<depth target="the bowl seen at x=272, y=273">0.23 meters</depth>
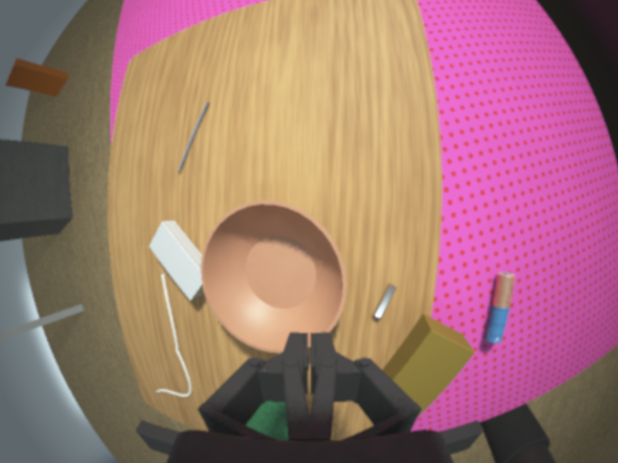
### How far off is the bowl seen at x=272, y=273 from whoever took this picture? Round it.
0.23 meters

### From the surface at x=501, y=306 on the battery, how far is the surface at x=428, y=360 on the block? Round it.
0.08 meters

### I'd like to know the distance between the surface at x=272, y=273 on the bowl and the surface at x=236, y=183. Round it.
0.1 meters

